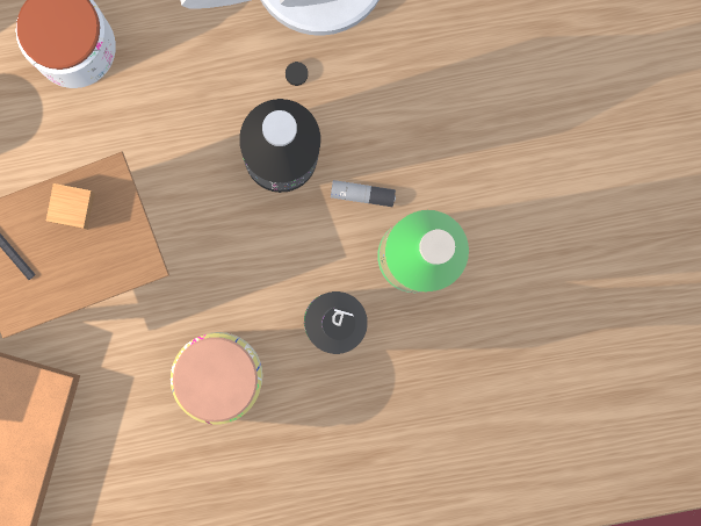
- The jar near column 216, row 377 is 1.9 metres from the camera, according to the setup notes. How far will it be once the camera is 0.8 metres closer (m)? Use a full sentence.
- It works out to 1.1 metres.
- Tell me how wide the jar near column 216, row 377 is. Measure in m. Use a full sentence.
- The width across the jar near column 216, row 377 works out to 0.09 metres.
